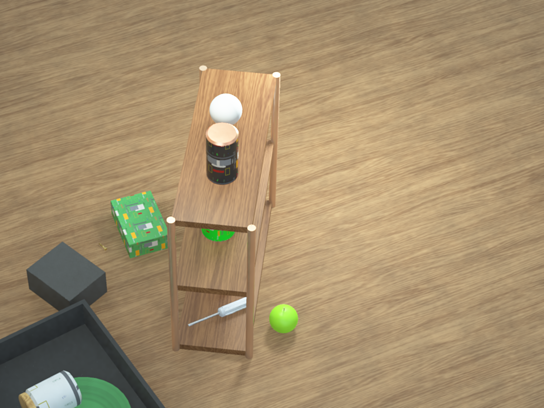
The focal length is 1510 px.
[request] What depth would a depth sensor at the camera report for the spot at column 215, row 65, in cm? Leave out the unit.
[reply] 399
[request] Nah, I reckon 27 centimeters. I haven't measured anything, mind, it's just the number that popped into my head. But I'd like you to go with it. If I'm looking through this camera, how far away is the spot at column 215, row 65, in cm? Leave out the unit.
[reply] 399
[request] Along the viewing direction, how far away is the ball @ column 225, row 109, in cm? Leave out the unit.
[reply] 317
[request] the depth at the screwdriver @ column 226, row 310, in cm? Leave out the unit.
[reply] 338
